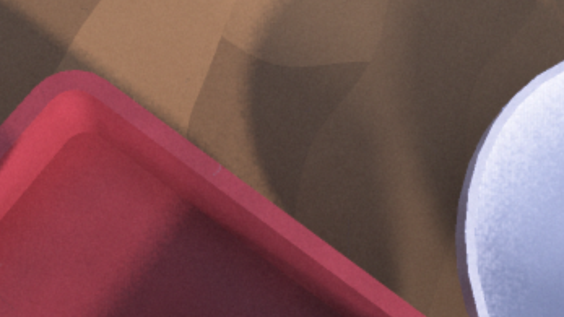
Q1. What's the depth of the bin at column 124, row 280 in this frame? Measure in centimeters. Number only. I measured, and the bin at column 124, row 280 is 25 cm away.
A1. 25

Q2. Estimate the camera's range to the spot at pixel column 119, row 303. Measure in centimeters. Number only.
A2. 24.8

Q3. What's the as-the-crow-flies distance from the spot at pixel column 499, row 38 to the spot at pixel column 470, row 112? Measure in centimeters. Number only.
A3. 4

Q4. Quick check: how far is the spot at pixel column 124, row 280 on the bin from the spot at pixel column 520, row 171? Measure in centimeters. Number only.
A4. 16.6

